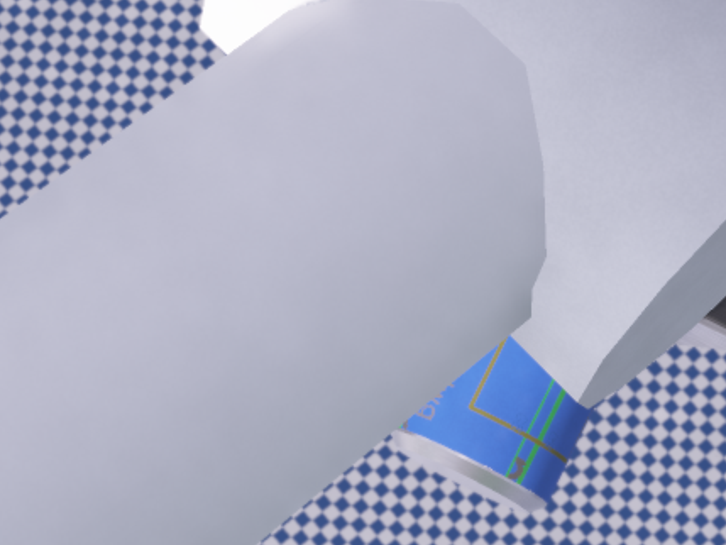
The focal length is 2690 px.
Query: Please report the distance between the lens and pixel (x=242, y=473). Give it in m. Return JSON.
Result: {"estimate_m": 0.467}
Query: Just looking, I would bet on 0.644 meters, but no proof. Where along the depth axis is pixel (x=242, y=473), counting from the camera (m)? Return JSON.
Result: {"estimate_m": 0.467}
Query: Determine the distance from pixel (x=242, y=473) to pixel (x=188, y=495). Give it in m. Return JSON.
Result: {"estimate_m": 0.012}
